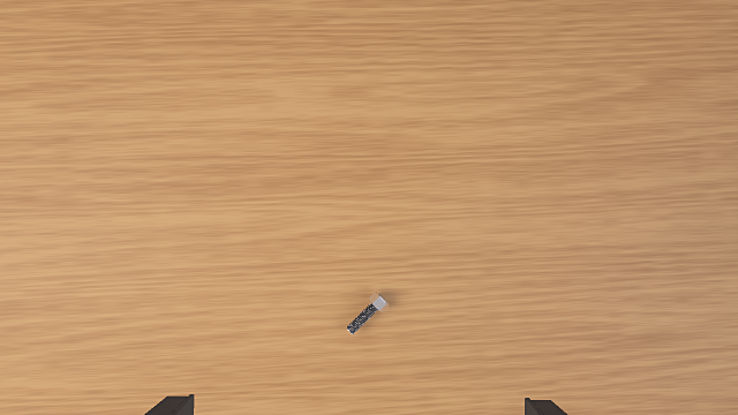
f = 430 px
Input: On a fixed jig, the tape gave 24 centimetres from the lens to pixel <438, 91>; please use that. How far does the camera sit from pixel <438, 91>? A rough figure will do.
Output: 24 centimetres
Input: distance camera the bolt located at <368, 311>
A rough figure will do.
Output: 23 centimetres
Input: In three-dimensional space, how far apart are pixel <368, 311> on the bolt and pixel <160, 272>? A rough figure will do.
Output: 12 centimetres
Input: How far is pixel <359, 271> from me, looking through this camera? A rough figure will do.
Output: 24 centimetres
